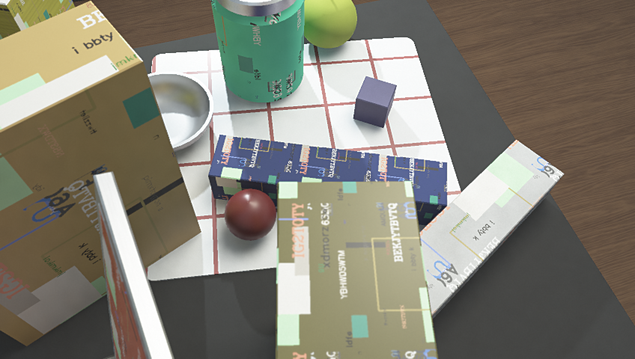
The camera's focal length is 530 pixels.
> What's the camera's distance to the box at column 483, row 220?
0.424 m
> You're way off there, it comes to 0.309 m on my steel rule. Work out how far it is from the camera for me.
0.309 m
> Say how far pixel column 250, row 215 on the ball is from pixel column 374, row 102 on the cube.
0.121 m
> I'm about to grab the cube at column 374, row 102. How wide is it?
0.024 m
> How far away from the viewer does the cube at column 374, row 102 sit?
0.362 m
